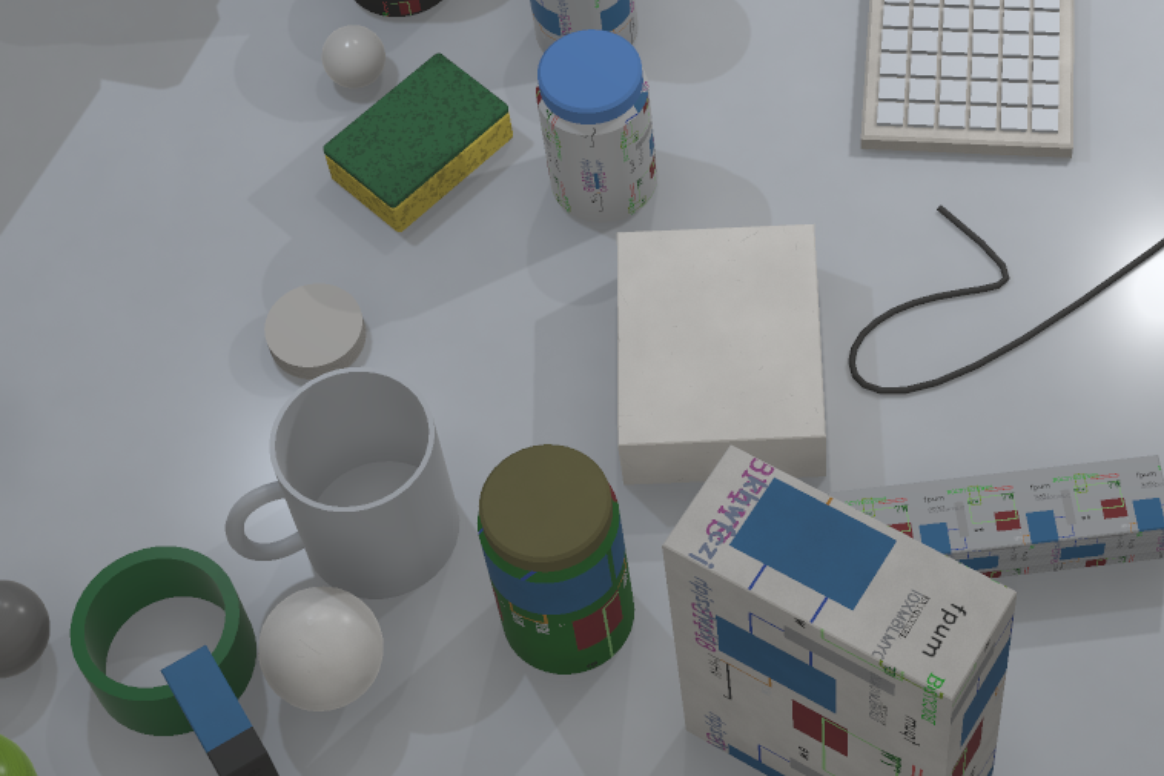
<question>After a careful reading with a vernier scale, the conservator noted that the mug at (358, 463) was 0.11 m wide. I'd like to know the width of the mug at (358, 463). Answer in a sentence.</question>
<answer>The mug at (358, 463) has a width of 0.11 m.</answer>
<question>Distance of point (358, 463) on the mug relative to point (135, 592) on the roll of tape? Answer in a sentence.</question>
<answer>The distance from point (135, 592) on the roll of tape to point (358, 463) on the mug is 0.14 m.</answer>
